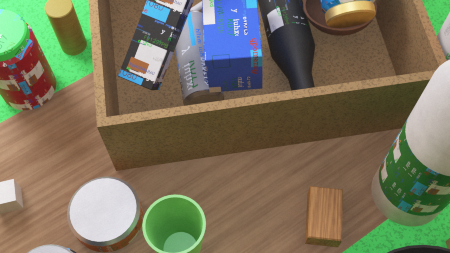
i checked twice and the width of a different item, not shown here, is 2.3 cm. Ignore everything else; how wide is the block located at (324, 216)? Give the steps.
Distance ≈ 66.9 cm
Edges: (306, 215), (342, 217)
Size in the image = √((342 − 306)² + (217 − 215)²) = 36 px
Focal length ≈ 580 px
Physical size = distance × size in the image / focal length = 66.9 × 36 / 580 = 4.2 cm
